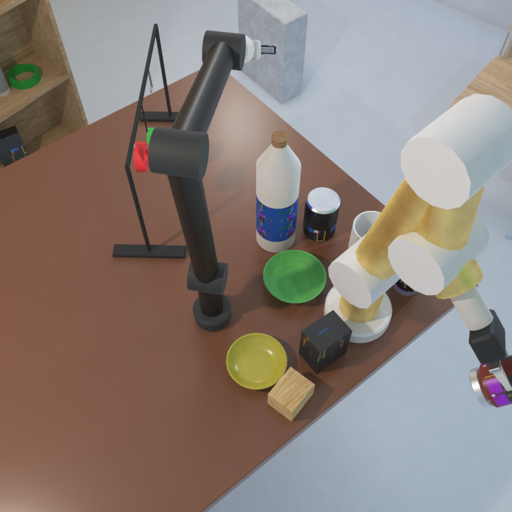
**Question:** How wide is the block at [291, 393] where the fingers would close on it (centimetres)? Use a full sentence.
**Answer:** Measured across, the block at [291, 393] comes to 6.2 cm.

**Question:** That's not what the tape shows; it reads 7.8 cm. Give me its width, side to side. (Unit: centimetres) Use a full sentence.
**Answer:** The block at [291, 393] measures 7.8 cm across.

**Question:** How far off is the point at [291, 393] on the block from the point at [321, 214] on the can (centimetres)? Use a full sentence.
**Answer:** The vector from the point at [321, 214] on the can to the point at [291, 393] on the block has a length of 48.2 cm.

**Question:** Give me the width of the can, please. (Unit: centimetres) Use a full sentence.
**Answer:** The physical width of the can comes out to 8.9 cm.

